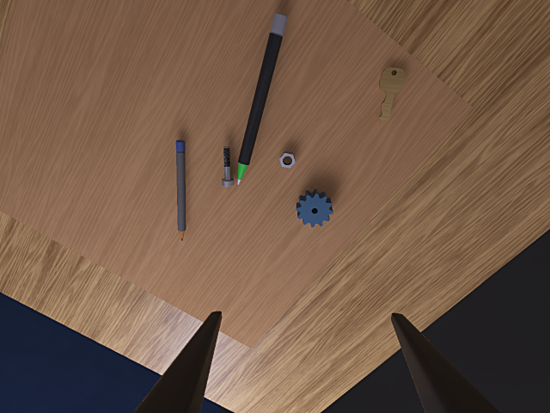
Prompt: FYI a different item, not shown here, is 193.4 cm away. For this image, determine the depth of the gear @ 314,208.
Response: 30.1 cm.

